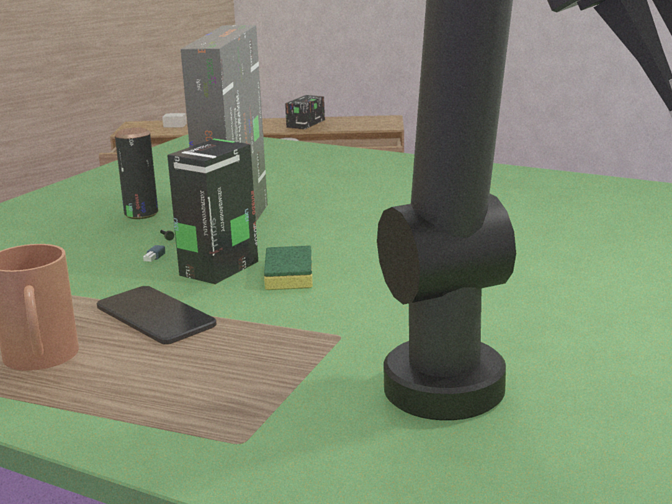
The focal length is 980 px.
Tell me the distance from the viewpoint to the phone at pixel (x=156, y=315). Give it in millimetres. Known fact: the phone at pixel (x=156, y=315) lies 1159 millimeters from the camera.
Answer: 1159 millimeters
